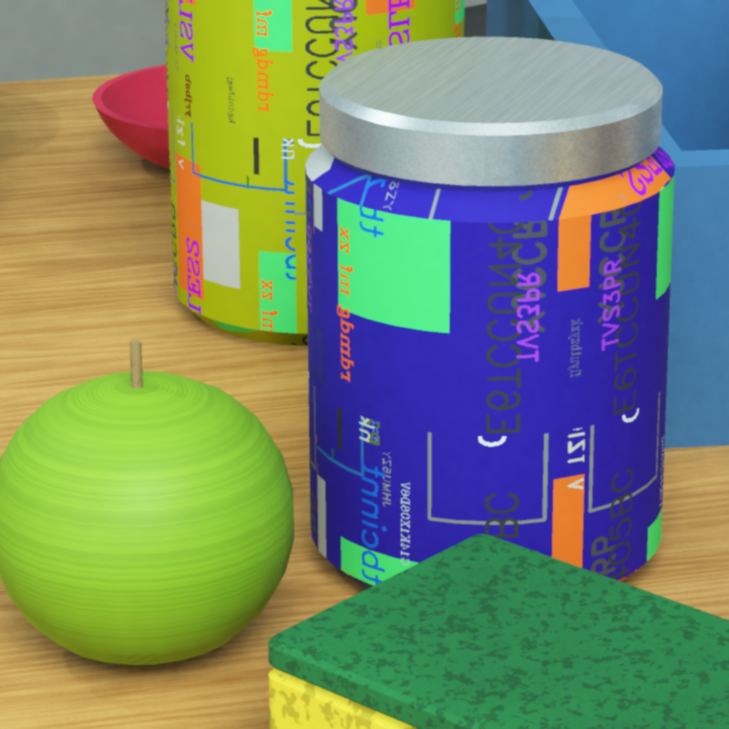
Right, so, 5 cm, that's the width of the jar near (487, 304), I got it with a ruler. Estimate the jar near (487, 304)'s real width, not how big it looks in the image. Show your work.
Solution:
Actual span = 5.0 cm (given)
So the width is 5.0 cm.
